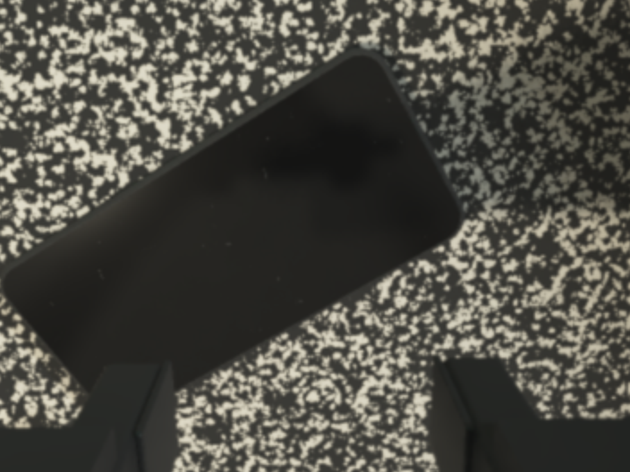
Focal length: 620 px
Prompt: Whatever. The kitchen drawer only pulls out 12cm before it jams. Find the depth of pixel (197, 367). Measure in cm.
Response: 21.6cm

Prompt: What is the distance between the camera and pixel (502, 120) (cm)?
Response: 20.3cm

